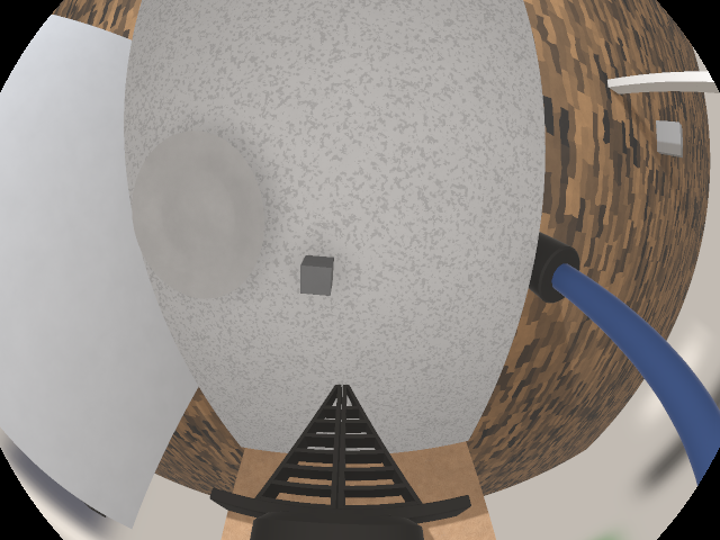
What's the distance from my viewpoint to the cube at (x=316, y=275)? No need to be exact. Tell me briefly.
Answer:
About 25 centimetres.
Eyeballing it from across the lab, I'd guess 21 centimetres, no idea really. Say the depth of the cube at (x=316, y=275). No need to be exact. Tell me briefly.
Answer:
Roughly 25 centimetres from the viewpoint.
